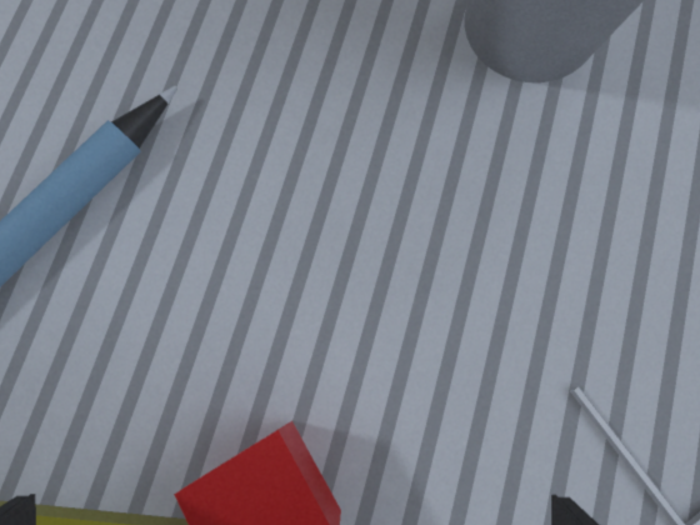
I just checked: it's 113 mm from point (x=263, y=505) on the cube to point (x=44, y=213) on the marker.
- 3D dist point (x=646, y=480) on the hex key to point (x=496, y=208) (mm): 93
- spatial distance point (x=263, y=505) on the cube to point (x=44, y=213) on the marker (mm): 113
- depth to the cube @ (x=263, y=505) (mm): 124
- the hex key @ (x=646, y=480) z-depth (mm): 151
